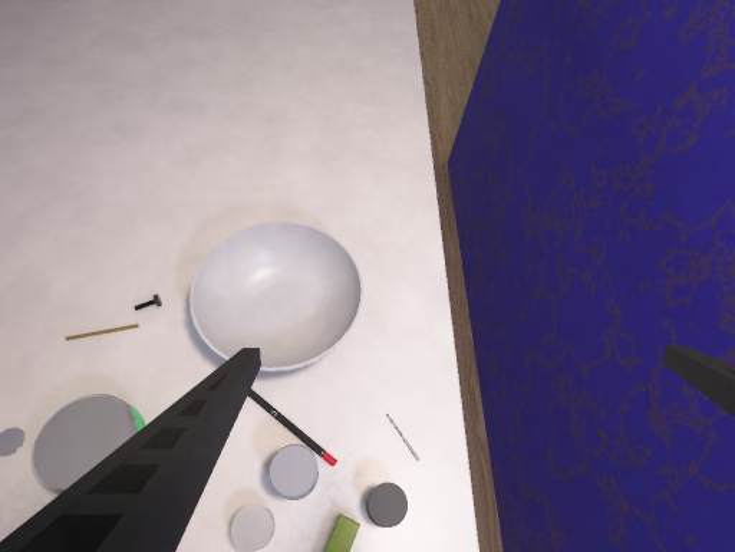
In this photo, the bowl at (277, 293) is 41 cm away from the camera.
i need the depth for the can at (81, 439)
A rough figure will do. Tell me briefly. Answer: In camera coordinates, the can at (81, 439) has a depth of 31 cm.
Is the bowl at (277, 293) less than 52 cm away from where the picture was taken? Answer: Yes
